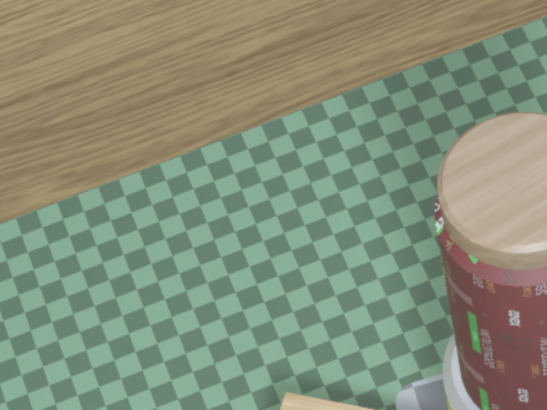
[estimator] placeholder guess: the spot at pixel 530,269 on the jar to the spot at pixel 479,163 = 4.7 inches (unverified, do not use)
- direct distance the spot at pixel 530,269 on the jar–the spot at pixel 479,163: 1.6 inches
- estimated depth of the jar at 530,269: 28.5 inches
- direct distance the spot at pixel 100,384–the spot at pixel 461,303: 12.7 inches
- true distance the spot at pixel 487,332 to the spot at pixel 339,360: 10.5 inches
